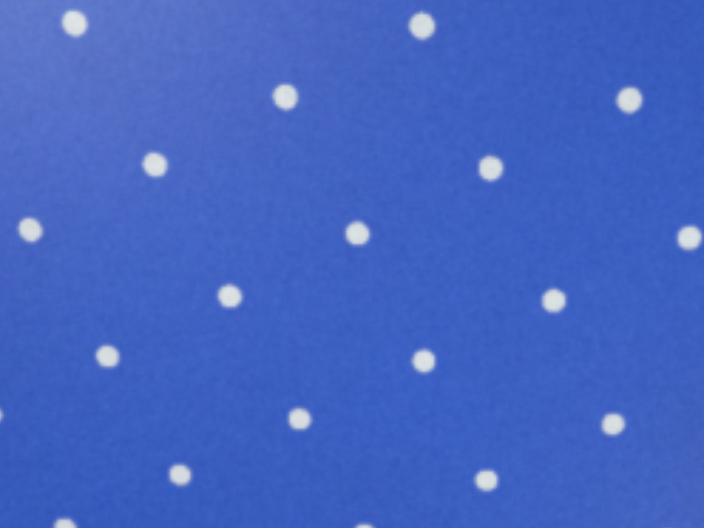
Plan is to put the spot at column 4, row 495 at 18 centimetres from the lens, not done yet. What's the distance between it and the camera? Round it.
23 centimetres
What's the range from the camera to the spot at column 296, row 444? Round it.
21 centimetres
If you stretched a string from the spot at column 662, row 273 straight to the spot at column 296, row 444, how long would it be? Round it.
9 centimetres
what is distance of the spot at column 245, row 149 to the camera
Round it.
20 centimetres
